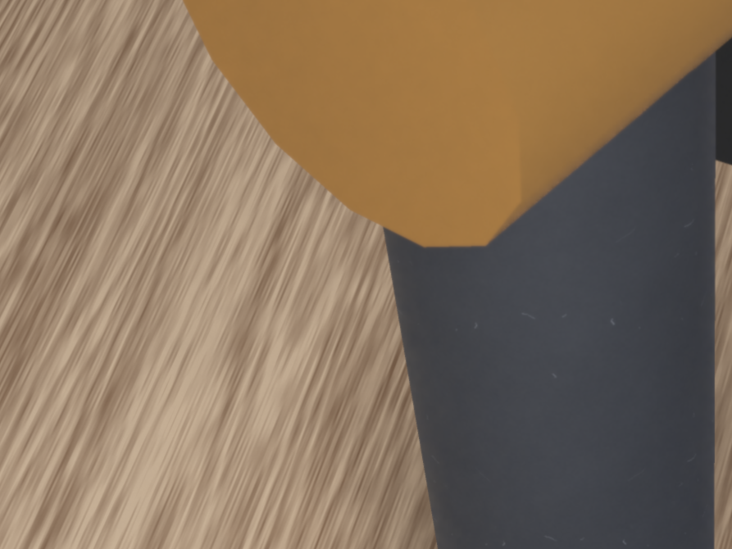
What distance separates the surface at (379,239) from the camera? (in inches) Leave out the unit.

34.8

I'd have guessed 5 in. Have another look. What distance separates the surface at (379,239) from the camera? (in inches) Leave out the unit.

34.8

